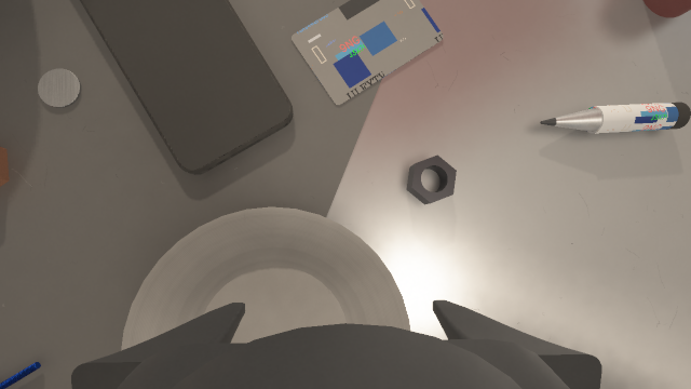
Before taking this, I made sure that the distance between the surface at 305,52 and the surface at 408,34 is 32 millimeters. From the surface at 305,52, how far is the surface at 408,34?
I get 32 millimeters.
